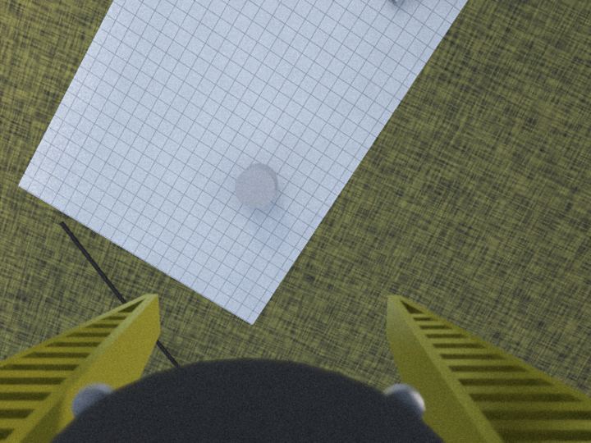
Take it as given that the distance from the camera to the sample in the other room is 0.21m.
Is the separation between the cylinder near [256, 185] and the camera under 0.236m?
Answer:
nope
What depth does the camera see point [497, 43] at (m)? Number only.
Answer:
0.351
